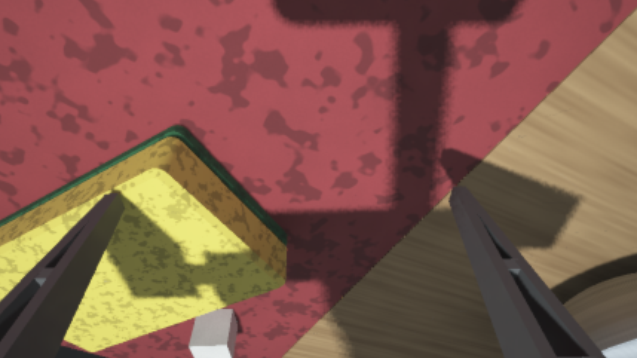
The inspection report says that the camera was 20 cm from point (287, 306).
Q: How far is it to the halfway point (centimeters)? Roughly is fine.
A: 10 cm.
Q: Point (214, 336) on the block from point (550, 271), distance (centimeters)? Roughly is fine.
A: 17 cm.
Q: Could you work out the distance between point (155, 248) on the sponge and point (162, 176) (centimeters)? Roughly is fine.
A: 3 cm.
